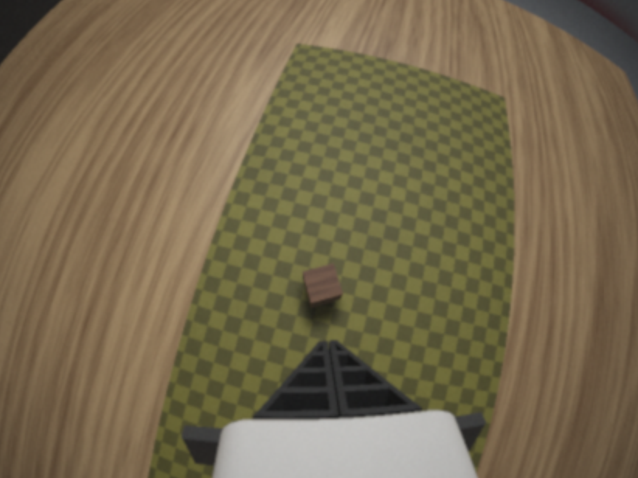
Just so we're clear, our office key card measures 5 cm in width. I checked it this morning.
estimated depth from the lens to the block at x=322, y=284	19 cm
